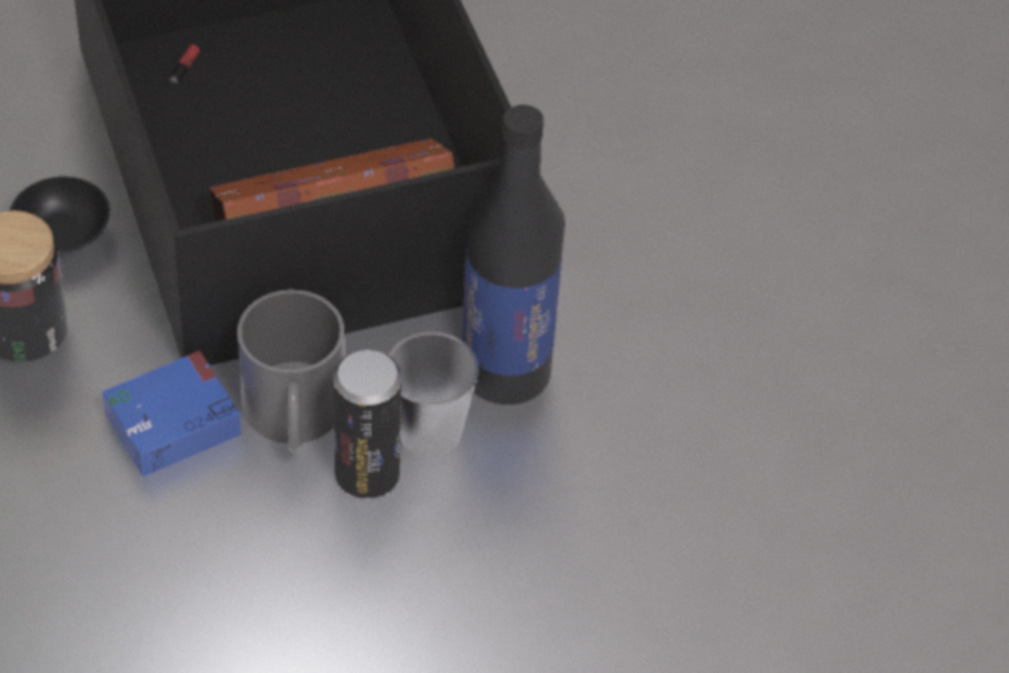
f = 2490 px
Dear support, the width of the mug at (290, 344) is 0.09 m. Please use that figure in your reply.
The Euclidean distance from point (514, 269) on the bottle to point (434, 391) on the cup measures 0.19 m.
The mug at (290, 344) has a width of 0.09 m.
